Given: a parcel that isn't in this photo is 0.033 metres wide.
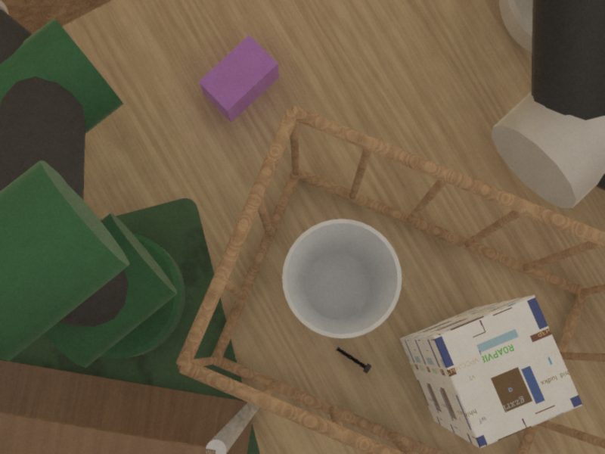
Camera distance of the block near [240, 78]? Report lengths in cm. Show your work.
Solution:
Actual size ≈ 6.0 cm
Edge pixels: (213, 103), (266, 53)
Size in the image = sqrt((266 - 213)^2 + (103 - 53)^2) = 73 px
Focal length ≈ 860 px
Depth = focal length * actual size / size in the image = 860 * 6.0 / 73 = 70.7 cm
